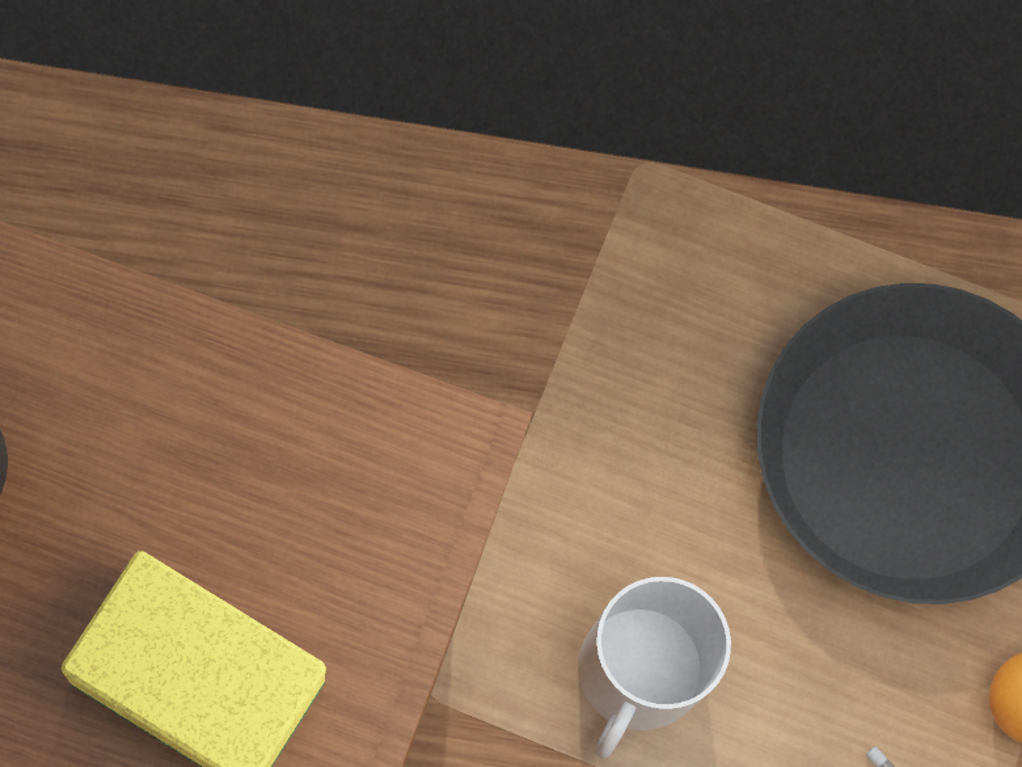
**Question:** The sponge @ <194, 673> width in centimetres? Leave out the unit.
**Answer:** 6.6

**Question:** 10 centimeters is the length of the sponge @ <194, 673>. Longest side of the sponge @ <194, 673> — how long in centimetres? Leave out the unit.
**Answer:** 10

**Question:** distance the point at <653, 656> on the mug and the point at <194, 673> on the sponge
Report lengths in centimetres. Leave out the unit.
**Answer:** 67

